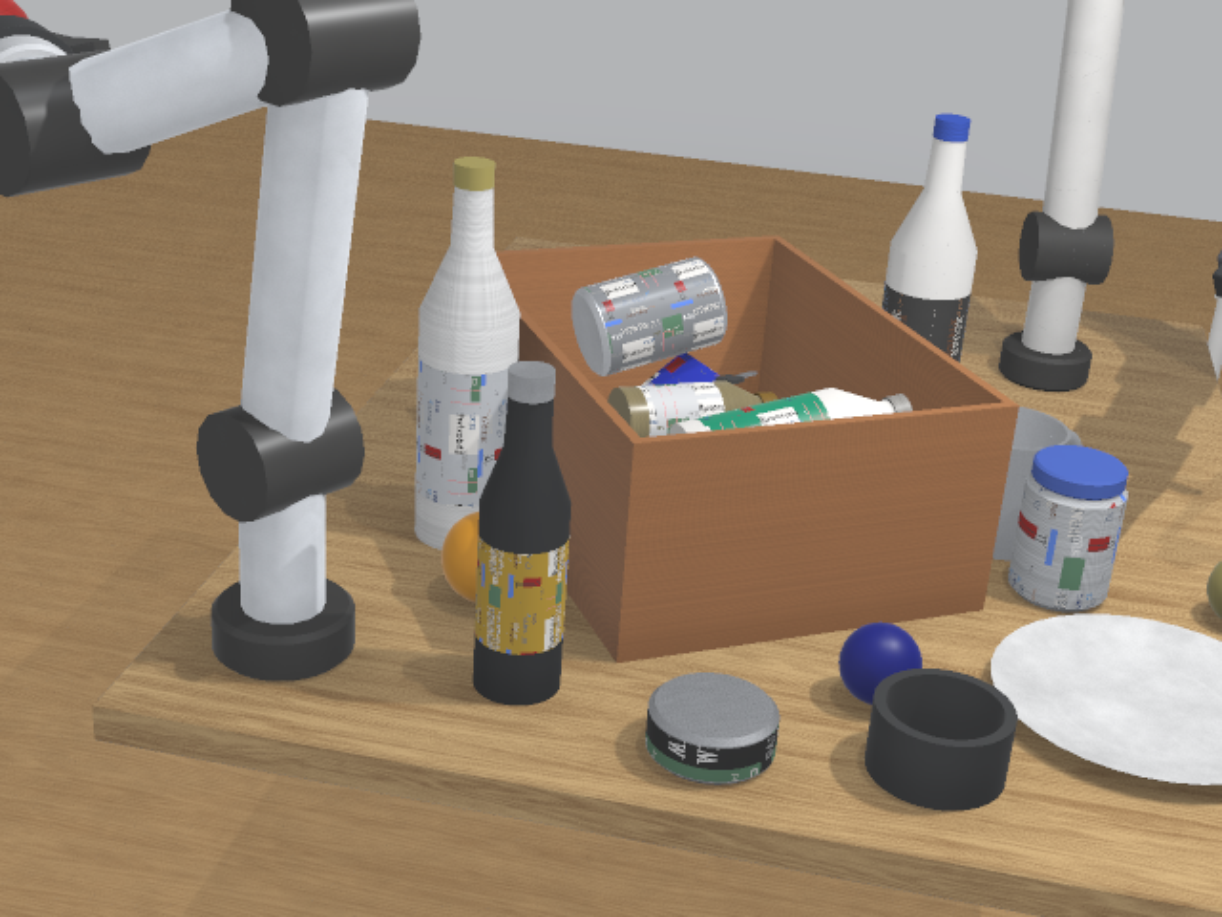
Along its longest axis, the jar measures 127 millimetres.
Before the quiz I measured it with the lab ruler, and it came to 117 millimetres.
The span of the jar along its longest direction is 117 millimetres.
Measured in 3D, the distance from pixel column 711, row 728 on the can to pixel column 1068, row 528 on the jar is 337 millimetres.
